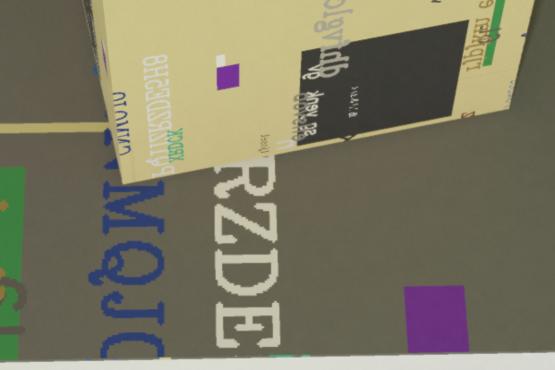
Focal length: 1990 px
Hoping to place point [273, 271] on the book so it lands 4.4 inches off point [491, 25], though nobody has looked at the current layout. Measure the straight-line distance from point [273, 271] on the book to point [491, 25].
2.2 inches.
